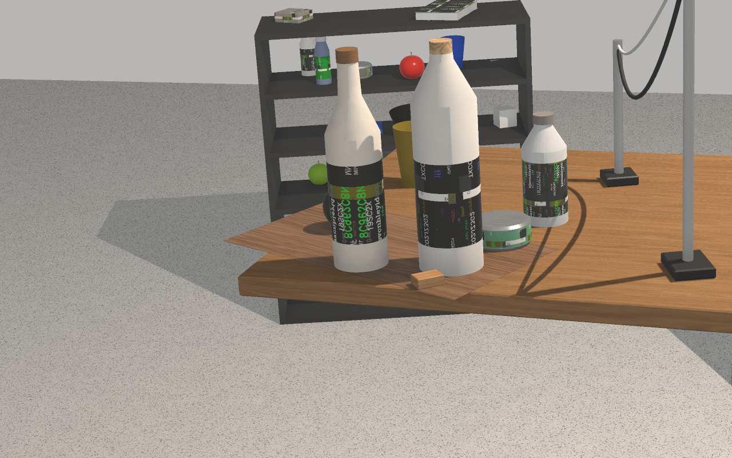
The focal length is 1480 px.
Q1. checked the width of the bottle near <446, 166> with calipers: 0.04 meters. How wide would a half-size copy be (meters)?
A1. 0.02 meters

